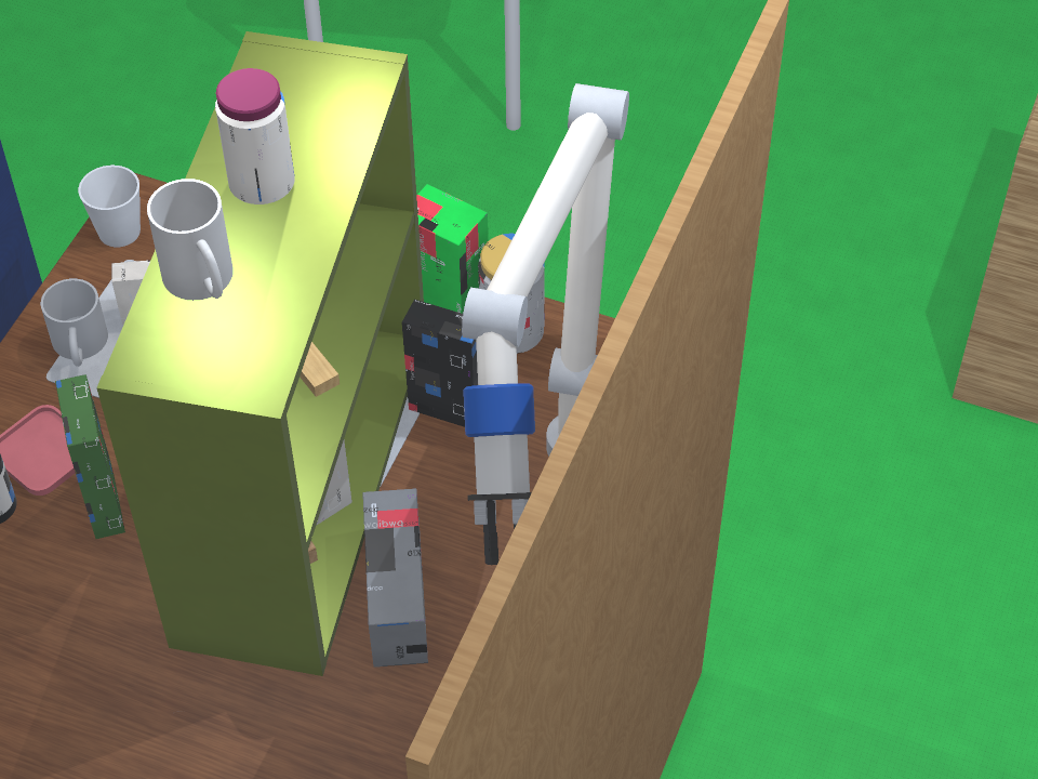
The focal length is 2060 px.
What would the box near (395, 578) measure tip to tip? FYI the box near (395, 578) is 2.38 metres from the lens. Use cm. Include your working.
Depth ≈ 238.0 cm (as stated)
Edge pixels: (388, 490), (399, 665)
Size in pixels = √((399 - 388)² + (665 - 490)²) = 175 px
Actual size = depth · size in pixels / focal length = 238.0 · 175 / 2060 = 20.2 cm
